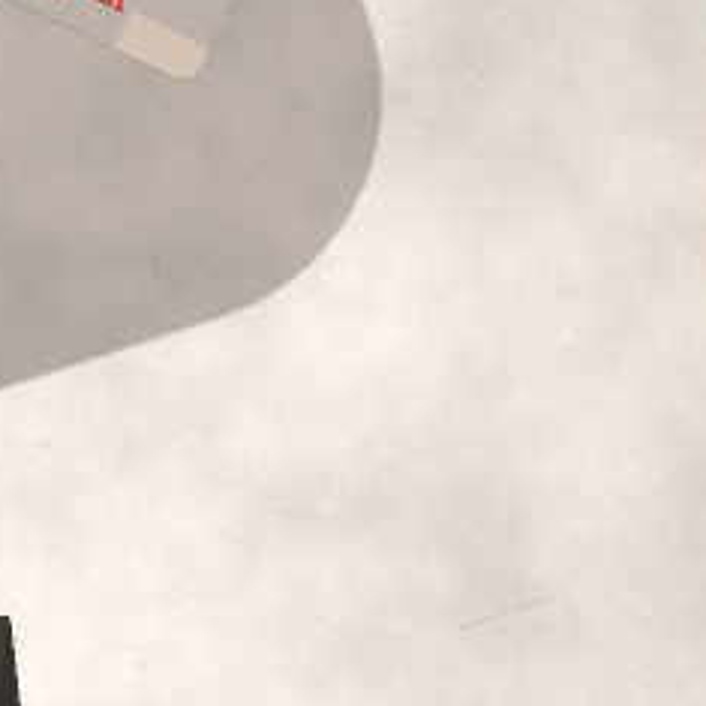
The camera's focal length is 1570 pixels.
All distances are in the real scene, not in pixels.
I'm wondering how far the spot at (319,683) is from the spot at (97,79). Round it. 13 centimeters
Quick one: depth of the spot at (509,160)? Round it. 32 centimeters
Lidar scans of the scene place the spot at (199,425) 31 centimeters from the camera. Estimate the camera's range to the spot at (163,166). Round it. 31 centimeters
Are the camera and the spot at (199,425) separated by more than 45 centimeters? nope
